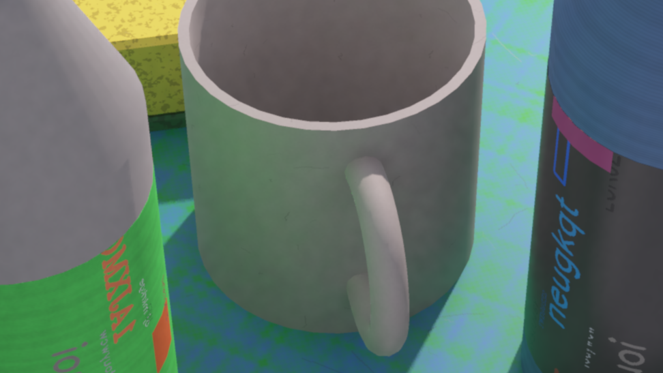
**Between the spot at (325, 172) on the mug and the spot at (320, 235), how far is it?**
Somewhere around 2.4 cm.

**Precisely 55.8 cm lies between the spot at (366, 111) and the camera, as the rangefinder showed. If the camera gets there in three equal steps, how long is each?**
That would be 18.6 cm.

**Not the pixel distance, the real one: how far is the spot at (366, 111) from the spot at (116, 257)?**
Straight line: 18.5 cm.

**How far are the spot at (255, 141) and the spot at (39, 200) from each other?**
It comes to 11.2 cm.

